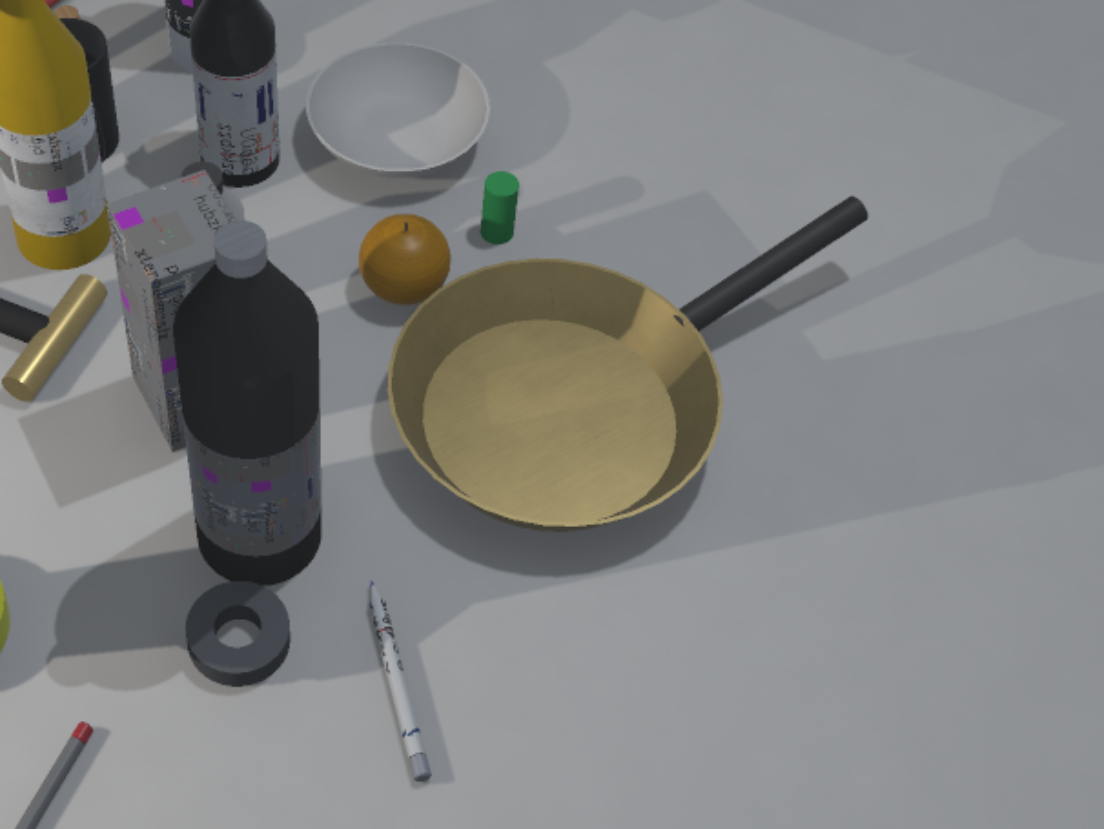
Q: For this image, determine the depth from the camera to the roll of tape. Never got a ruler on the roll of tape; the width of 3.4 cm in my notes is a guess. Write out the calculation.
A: Real size ≈ 6.8 cm
Opposite edges: (186, 634), (288, 634)
Apparent size = 288 - 186 = 102 px
Focal length ≈ 1800 px
Depth = focal length × real size / apparent size = 1800 × 6.8 / 102 = 120.0 cm
